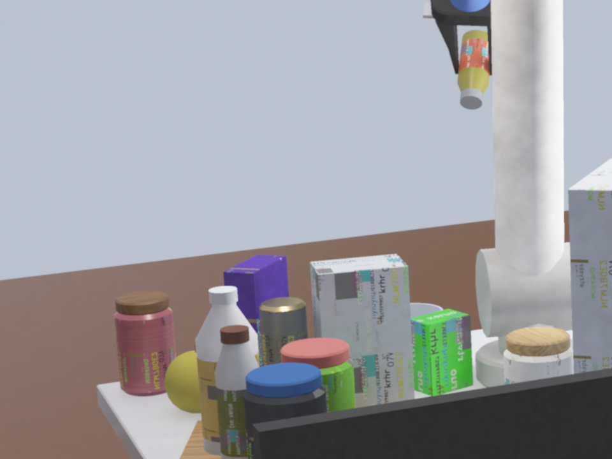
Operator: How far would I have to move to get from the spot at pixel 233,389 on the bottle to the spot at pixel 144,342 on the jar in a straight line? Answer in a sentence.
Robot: The Euclidean distance from the spot at pixel 233,389 on the bottle to the spot at pixel 144,342 on the jar measures 0.31 metres.
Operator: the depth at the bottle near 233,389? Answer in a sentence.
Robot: The bottle near 233,389 has a depth from the camera of 1.77 metres.
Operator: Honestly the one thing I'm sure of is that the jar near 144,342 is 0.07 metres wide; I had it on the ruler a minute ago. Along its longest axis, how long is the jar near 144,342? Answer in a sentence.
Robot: The longest visible dimension of the jar near 144,342 is 0.13 metres.
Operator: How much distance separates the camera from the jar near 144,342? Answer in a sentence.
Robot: In camera coordinates, the jar near 144,342 has a depth of 2.11 metres.
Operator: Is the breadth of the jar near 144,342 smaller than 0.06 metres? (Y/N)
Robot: N.
